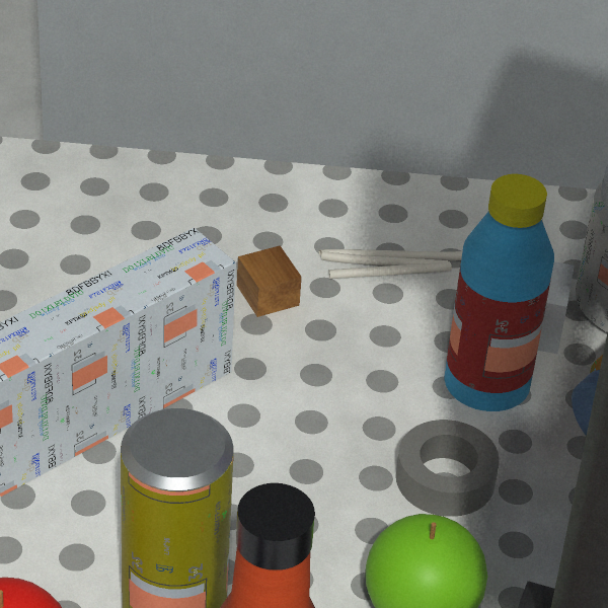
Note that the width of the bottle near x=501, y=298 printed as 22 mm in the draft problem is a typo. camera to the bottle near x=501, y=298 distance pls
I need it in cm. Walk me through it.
True size: about 5.0 cm
Edge pixels: (457, 285), (546, 300)
Size in pixels = sqrt((546 - 457)^2 + (300 - 285)^2) = 90 px
Focal length: about 1950 px
Distance = focal length * true size / size in pixels = 1950 * 5.0 / 90 = 108.3 cm
